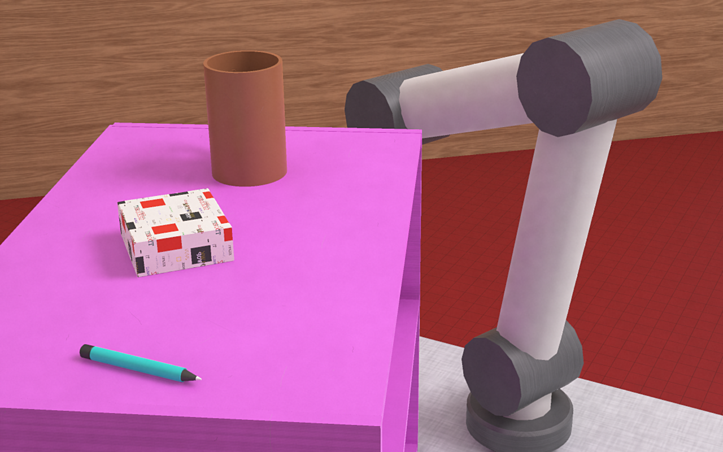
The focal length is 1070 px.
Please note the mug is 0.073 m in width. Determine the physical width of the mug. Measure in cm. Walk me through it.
True size = 7.3 cm, as given
No estimate is needed, so the answer is 7.3 cm.
